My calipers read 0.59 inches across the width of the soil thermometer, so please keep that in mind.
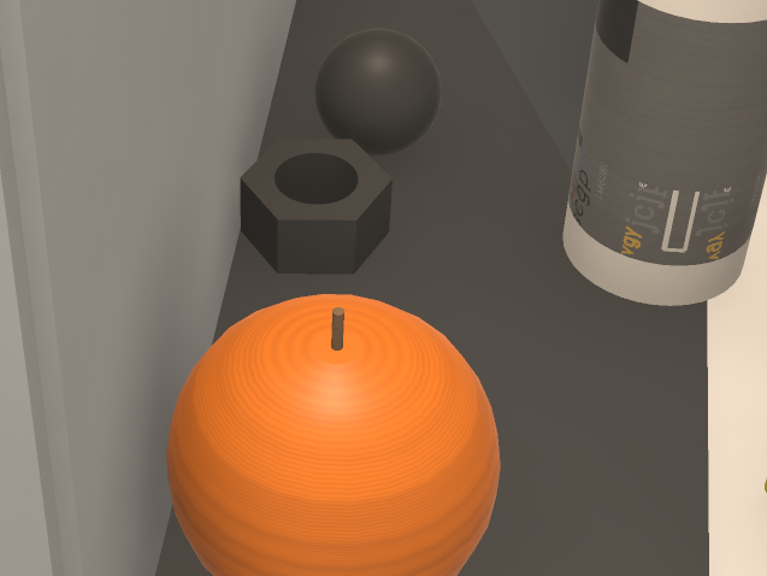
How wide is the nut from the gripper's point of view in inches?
1.7 inches
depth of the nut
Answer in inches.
17.5 inches
